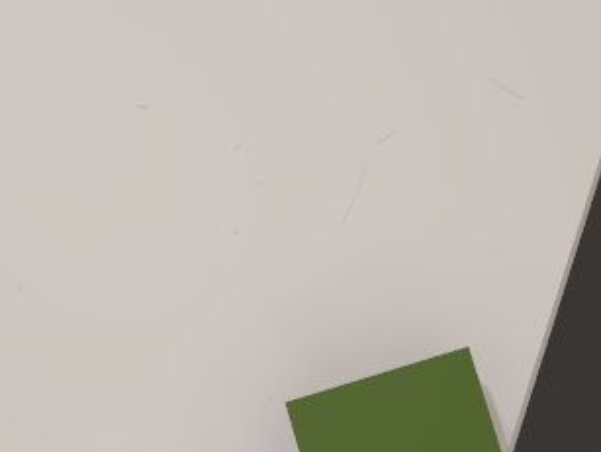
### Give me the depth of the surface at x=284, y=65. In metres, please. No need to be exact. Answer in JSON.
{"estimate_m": 0.27}

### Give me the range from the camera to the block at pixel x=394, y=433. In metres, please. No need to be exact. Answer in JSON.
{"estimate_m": 0.23}

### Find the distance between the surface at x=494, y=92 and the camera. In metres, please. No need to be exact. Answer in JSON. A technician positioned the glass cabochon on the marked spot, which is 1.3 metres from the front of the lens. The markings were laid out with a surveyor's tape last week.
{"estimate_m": 0.27}

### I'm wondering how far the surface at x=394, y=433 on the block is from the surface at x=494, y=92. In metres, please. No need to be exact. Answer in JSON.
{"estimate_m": 0.1}

